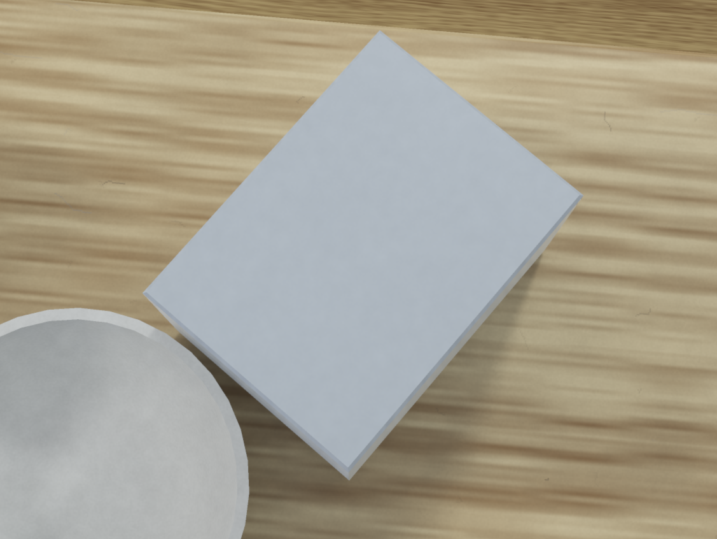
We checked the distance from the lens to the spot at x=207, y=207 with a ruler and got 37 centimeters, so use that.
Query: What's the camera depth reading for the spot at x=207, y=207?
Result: Depth: 37 centimeters.
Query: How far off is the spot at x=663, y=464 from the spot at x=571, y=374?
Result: Straight line: 4 centimeters.
